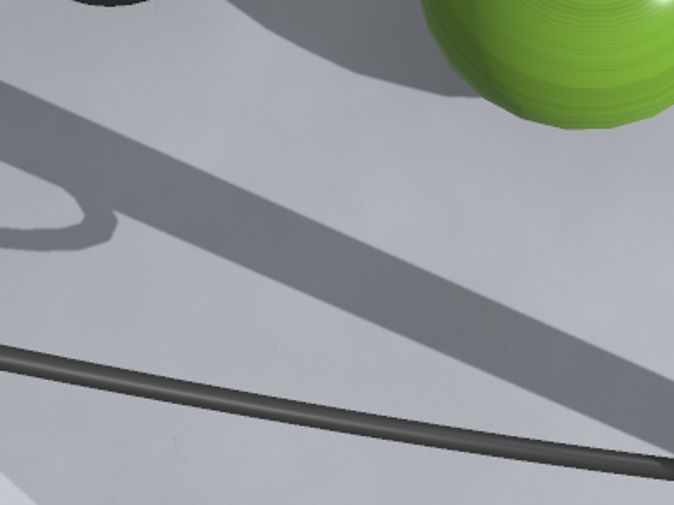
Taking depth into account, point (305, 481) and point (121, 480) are 5 centimetres apart.
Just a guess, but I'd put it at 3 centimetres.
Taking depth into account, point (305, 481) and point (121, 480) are 5 centimetres apart.
